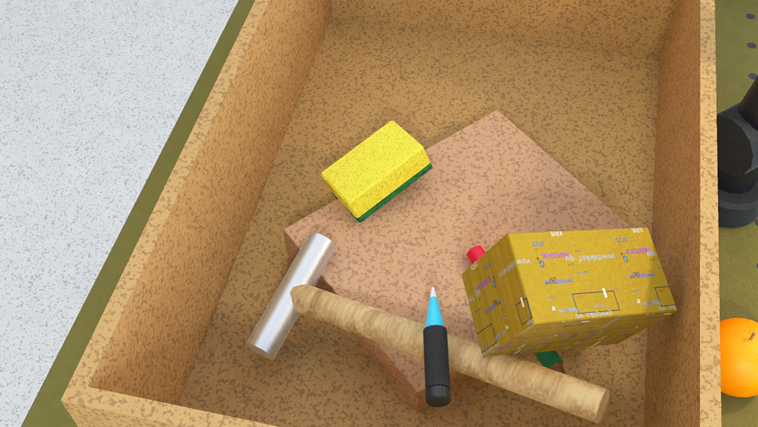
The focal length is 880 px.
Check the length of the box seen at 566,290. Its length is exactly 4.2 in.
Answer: 4.2 in.
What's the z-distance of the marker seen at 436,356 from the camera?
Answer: Depth: 18.5 in.
